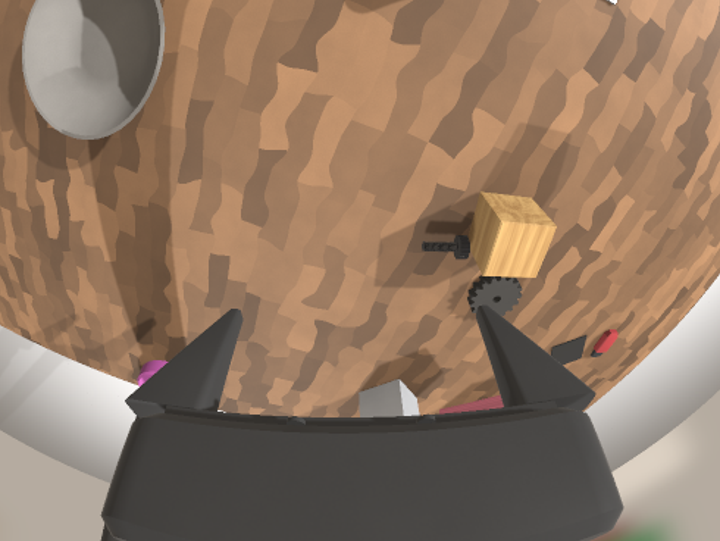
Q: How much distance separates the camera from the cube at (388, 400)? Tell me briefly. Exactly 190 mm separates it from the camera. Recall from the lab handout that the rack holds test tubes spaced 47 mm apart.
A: 190 mm.
